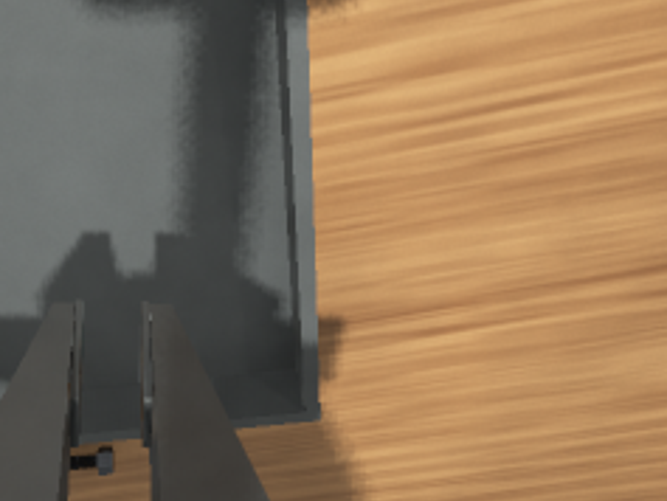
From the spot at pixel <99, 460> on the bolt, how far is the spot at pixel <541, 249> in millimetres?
152 millimetres.
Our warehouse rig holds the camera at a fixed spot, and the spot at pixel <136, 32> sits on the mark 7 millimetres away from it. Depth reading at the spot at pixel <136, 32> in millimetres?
7 millimetres can't be right. It looks like about 171 millimetres.
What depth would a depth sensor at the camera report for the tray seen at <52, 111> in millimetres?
178 millimetres.
